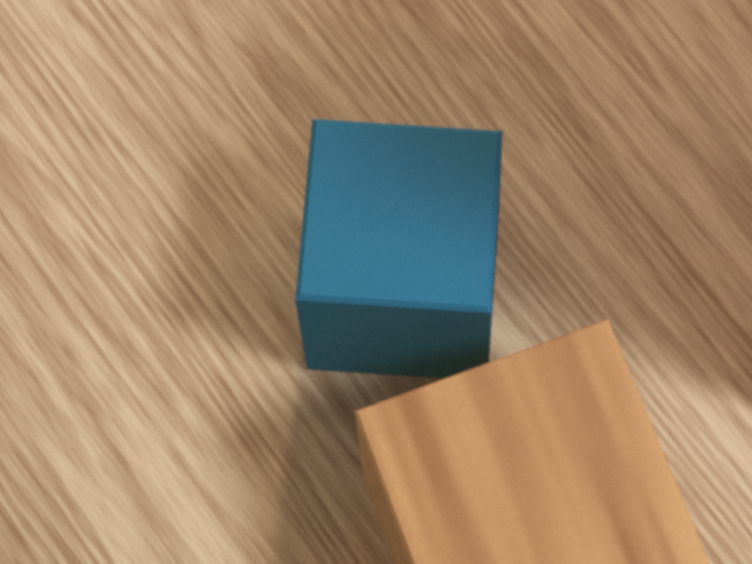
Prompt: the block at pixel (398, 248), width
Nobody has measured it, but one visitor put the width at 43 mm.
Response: 34 mm

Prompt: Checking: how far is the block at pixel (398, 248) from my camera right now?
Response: 482 mm

